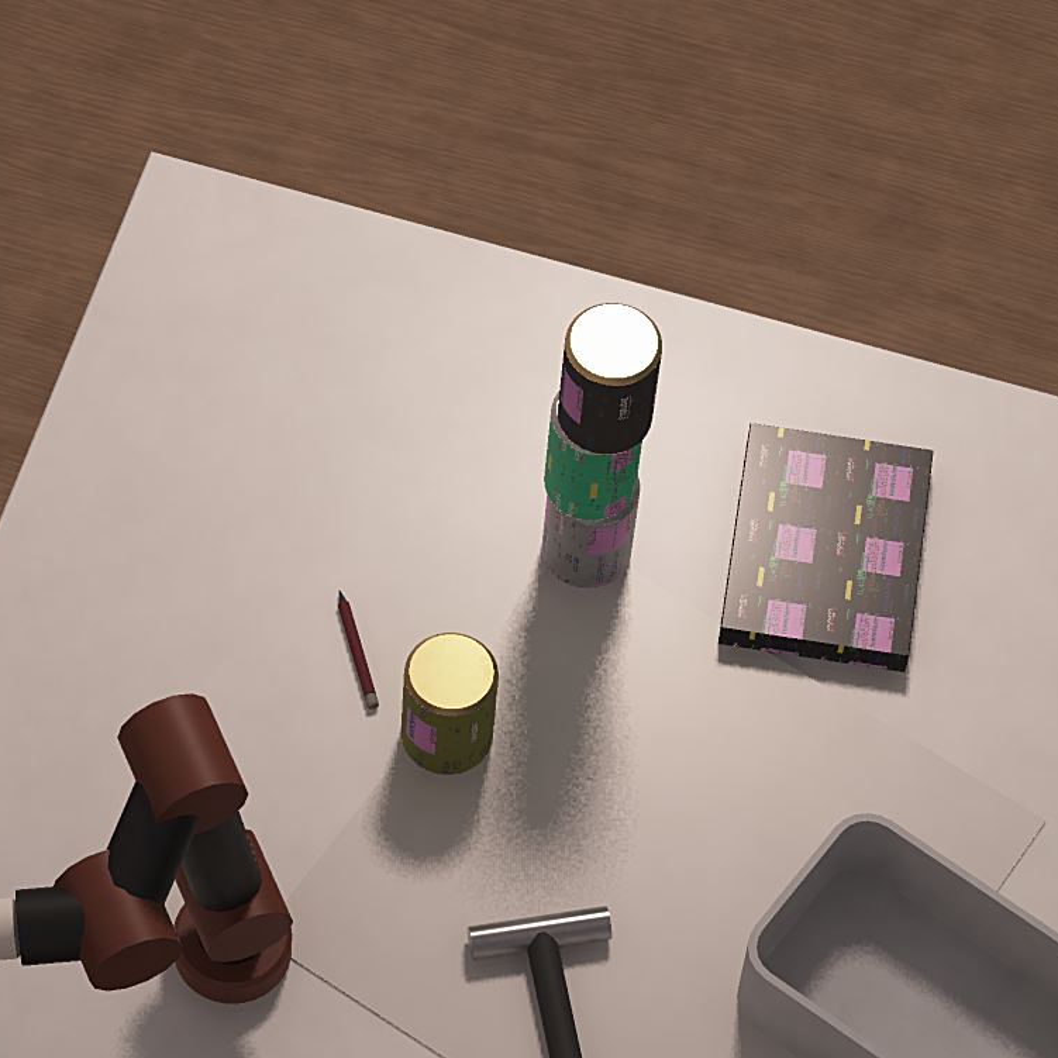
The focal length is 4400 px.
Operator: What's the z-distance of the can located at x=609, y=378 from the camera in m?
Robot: About 3.32 meters
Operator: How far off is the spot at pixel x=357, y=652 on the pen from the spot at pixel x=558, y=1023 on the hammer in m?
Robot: About 0.37 meters
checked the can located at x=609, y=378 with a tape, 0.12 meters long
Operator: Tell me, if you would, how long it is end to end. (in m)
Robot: 0.12 meters
